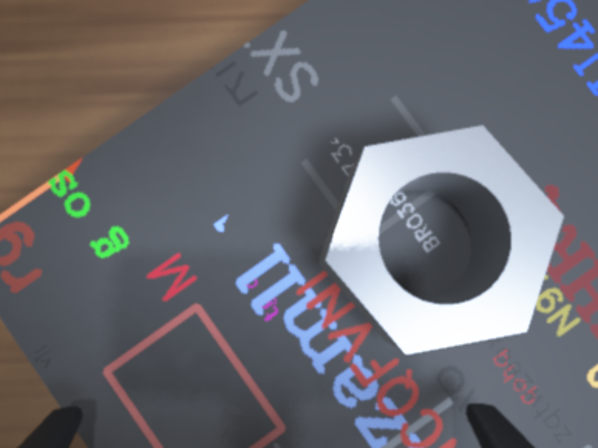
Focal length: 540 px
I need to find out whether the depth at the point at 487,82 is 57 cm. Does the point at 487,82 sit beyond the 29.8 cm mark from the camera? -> No.
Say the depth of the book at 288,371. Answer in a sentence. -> Along the camera's viewing axis, the book at 288,371 is 11.6 cm out.
